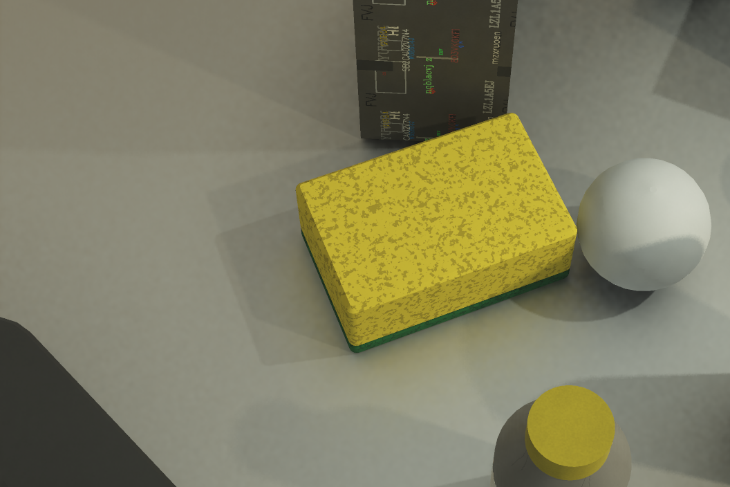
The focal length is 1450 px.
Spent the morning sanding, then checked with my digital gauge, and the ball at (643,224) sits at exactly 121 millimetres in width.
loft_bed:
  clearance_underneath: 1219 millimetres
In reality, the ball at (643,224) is 121 millimetres wide.
